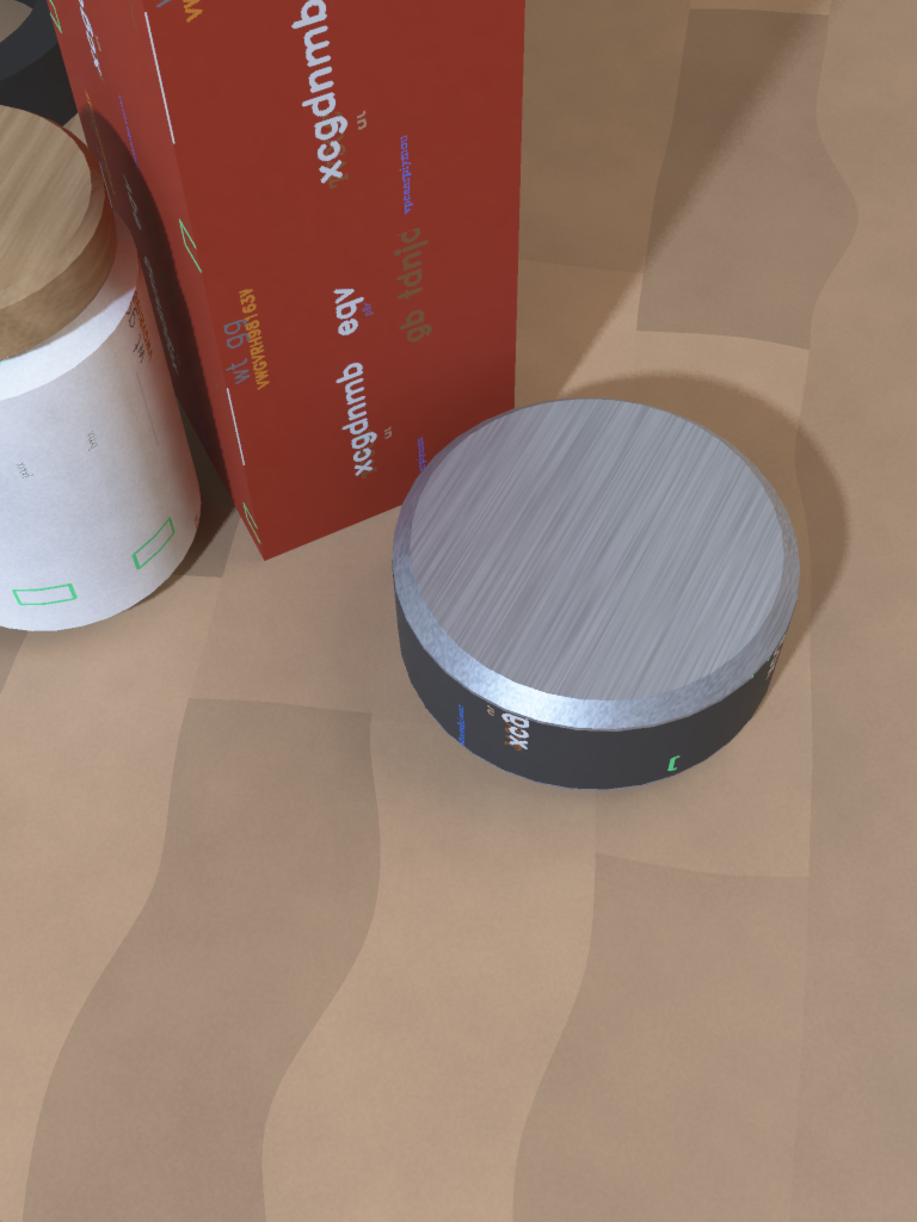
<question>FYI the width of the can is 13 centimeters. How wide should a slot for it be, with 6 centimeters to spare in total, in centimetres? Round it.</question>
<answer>19 centimeters</answer>
